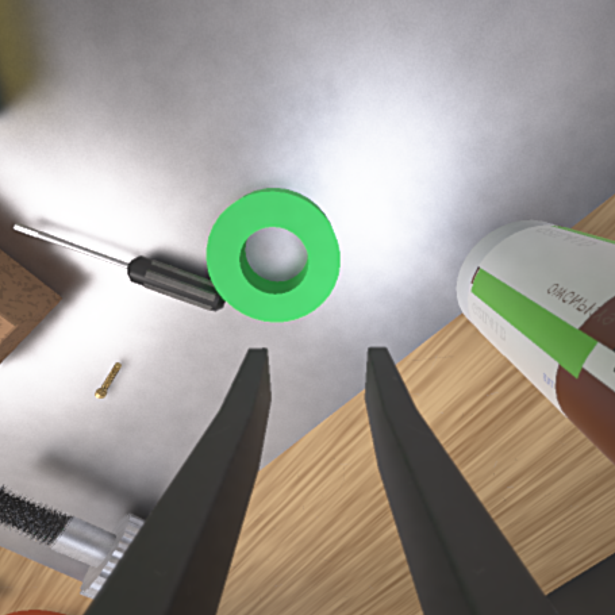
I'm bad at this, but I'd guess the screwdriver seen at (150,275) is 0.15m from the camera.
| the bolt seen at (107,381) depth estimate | 0.206m. |
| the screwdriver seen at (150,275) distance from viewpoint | 0.17m. |
